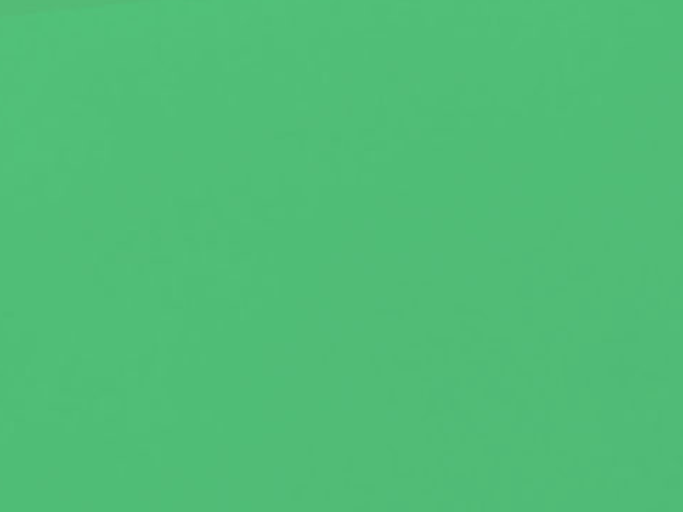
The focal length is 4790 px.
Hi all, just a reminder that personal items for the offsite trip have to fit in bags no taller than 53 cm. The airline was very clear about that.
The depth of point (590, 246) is 32.9 cm.
